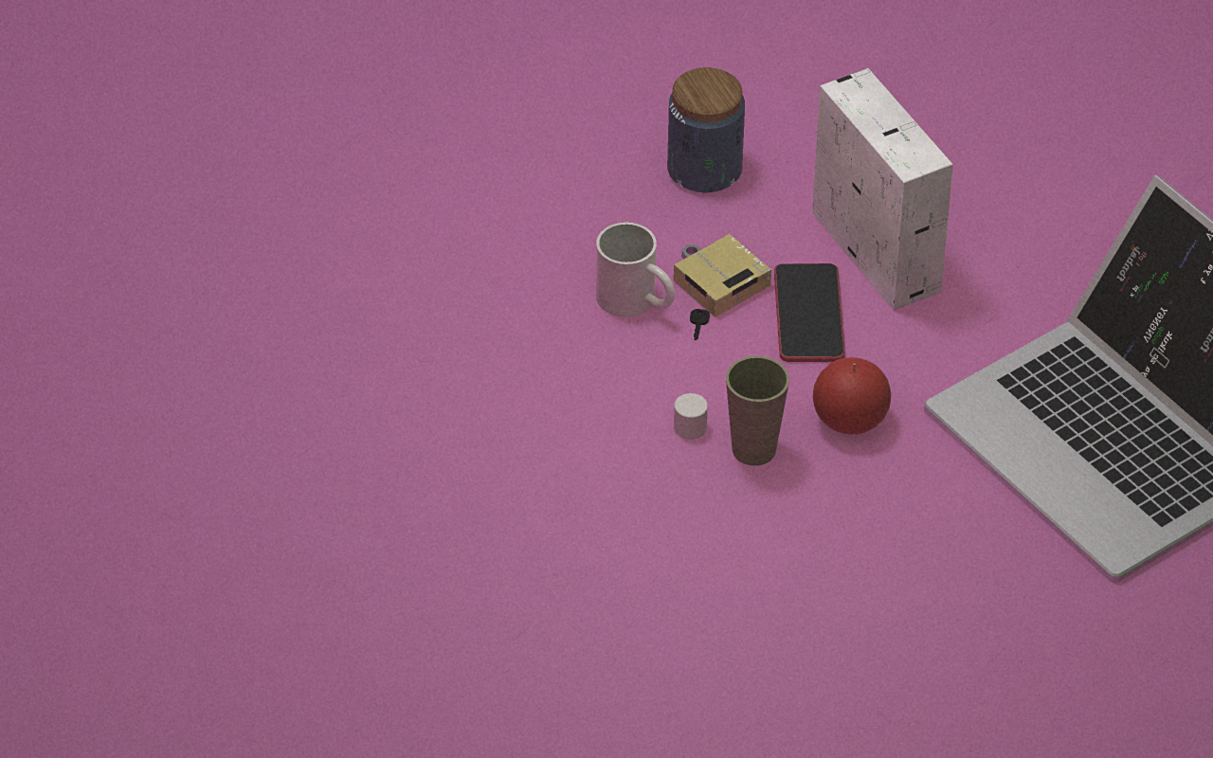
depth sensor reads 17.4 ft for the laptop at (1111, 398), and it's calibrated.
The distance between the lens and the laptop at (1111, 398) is 17.4 ft.
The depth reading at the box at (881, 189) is 17.5 ft.
